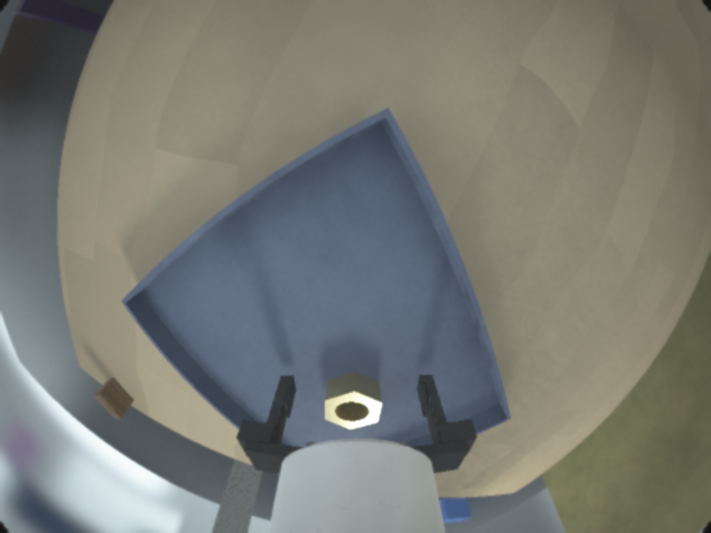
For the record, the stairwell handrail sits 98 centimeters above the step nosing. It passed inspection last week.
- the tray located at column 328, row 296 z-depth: 13.4 centimeters.
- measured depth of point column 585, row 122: 9.8 centimeters.
